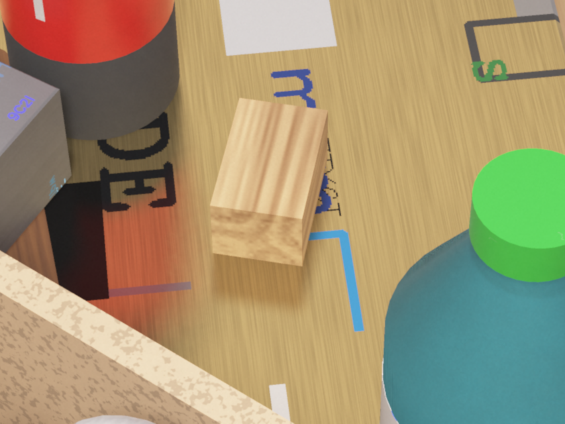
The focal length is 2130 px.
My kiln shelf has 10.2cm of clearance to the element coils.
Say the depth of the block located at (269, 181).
about 70.4cm
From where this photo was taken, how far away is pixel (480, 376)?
about 51.7cm
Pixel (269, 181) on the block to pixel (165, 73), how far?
about 6.7cm
